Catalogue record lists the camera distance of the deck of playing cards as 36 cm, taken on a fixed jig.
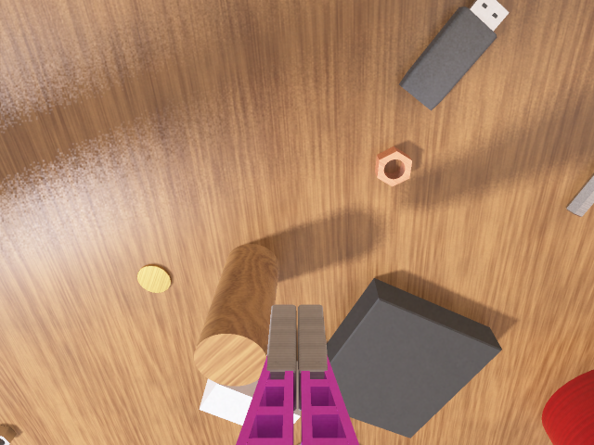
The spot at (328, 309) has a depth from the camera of 24.6 cm.
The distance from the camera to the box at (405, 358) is 23.6 cm.
